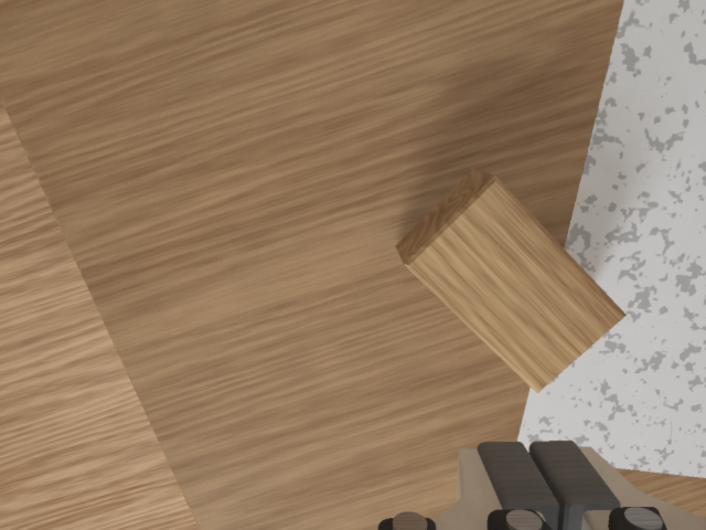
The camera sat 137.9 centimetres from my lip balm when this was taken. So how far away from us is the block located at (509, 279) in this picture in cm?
19.5
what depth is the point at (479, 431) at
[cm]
24.4
